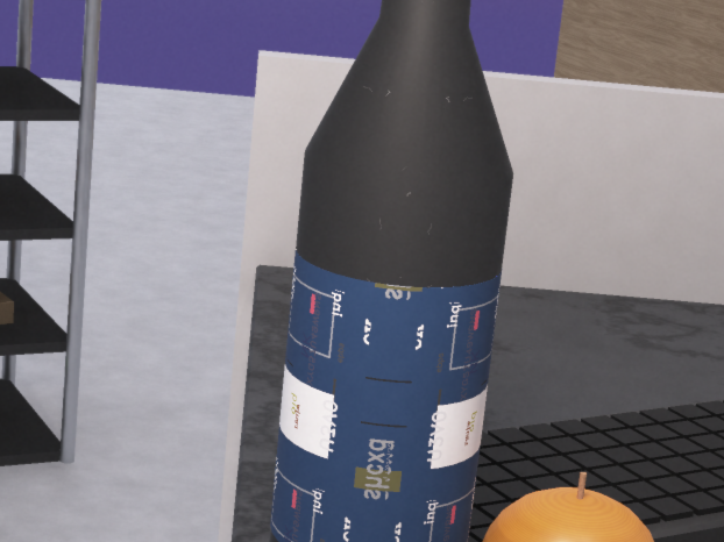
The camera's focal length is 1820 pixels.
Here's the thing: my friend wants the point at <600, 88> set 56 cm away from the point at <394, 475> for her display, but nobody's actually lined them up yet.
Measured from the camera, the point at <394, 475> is 65.2 cm away.
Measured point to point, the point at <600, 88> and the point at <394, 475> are 55.9 cm apart.
